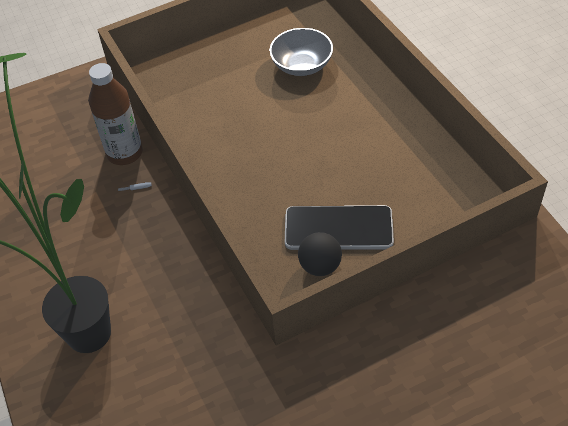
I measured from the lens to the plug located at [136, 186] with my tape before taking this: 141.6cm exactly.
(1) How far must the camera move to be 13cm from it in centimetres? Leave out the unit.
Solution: 128.6
